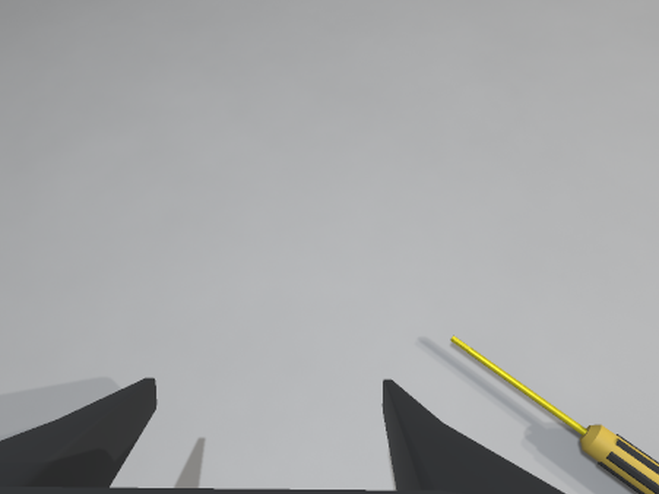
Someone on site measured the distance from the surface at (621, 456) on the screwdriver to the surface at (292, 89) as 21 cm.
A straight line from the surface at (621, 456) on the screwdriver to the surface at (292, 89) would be 21 cm long.
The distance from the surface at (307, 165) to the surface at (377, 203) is 3.9 cm.
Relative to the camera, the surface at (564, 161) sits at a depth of 21.2 cm.
